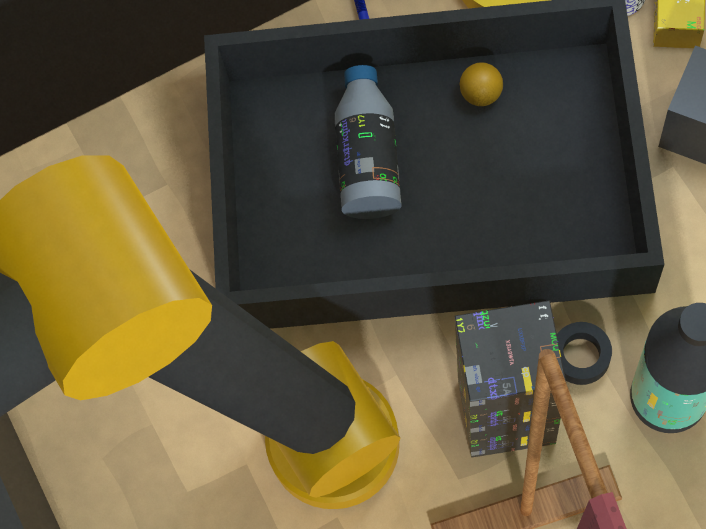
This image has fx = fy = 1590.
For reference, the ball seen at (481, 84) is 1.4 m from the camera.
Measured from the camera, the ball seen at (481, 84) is 1.4 m away.
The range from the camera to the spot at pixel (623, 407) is 1.3 m.
